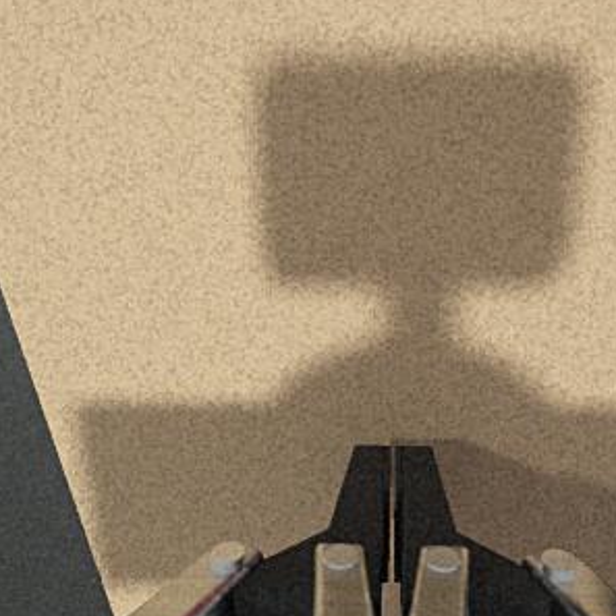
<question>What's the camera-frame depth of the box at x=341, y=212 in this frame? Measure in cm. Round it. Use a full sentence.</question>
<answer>Along the camera's viewing axis, the box at x=341, y=212 is 11 cm out.</answer>
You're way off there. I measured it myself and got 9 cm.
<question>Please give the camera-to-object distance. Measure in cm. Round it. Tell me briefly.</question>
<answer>The depth of the box at x=341, y=212 is 9 cm.</answer>
